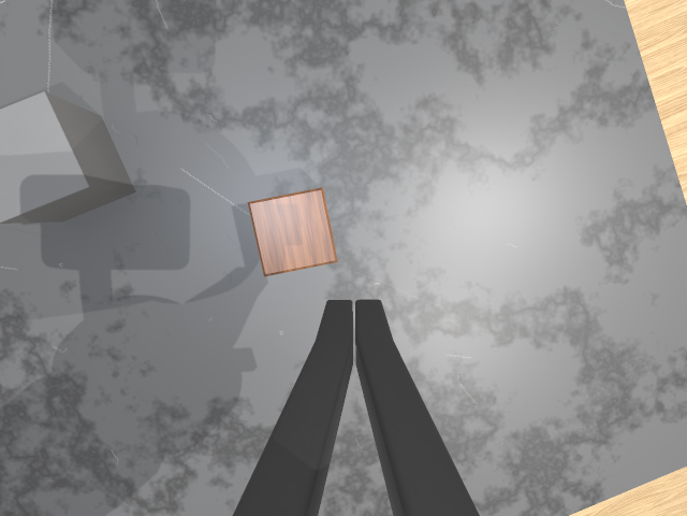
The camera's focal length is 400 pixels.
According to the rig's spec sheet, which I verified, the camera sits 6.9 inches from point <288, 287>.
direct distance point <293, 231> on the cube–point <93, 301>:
3.9 inches
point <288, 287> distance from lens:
6.9 inches
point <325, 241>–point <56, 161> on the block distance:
3.7 inches
